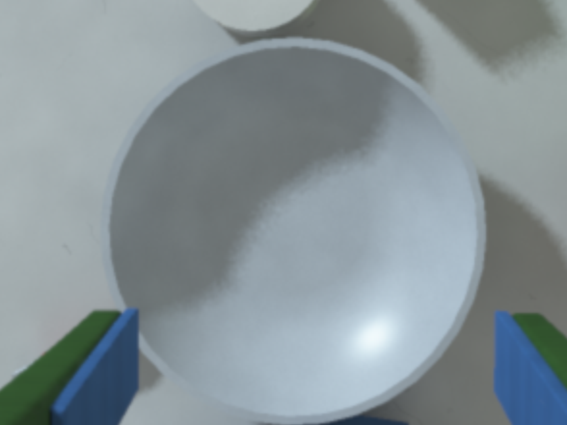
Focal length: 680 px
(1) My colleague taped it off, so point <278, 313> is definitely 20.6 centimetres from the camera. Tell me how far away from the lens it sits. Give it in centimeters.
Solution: 20.6 cm
